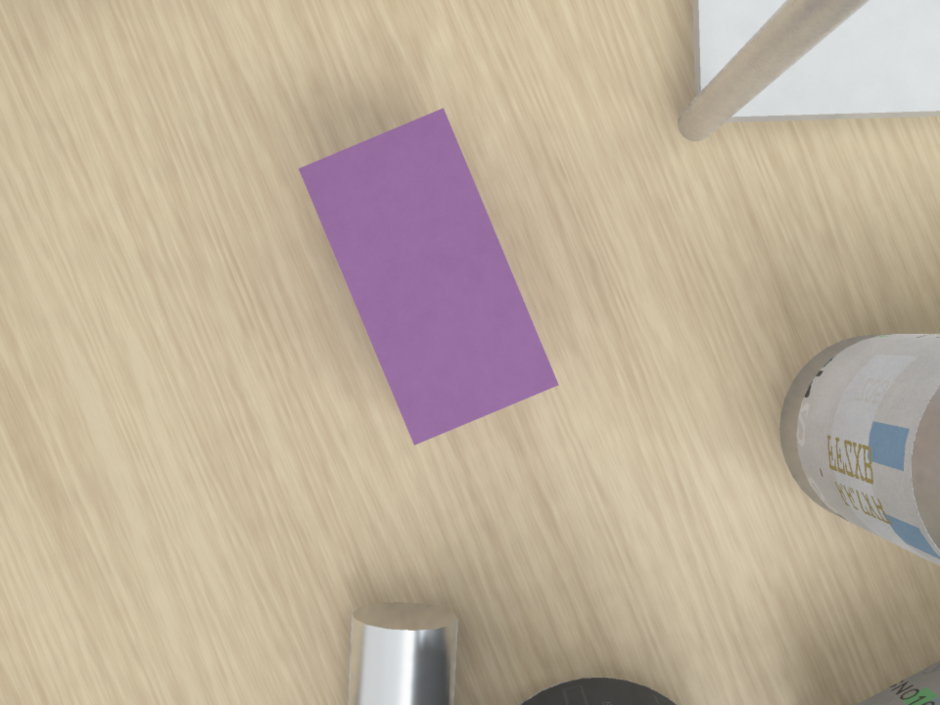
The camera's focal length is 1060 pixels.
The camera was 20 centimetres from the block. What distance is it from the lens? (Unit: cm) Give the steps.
Depth = 20.0 cm (as stated)
No estimate is needed, so the answer is 20.0 cm.
